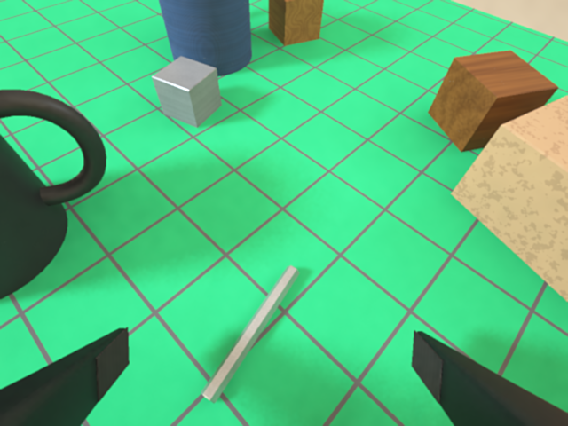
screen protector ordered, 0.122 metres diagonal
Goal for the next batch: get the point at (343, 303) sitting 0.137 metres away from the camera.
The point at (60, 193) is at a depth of 0.159 metres.
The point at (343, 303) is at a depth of 0.157 metres.
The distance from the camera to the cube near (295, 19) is 0.284 metres.
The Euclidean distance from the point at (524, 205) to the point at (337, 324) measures 0.111 metres.
